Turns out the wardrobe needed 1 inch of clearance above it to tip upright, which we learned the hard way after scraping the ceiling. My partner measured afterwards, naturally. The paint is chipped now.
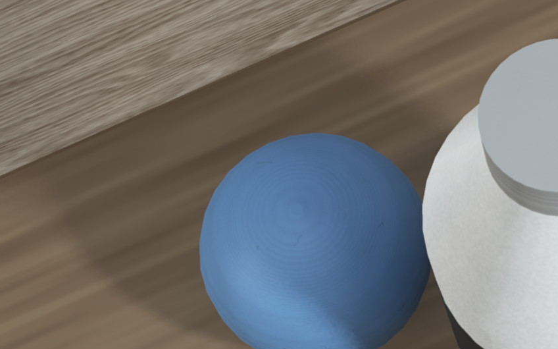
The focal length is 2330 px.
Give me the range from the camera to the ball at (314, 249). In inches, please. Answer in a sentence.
I'd say 21.2 inches.
